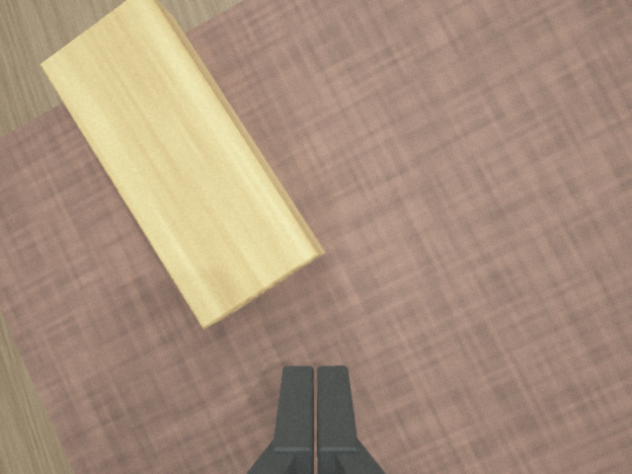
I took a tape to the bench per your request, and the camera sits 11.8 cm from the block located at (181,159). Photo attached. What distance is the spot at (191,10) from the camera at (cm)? roughly 13.9 cm
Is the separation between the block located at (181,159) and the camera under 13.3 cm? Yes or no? yes
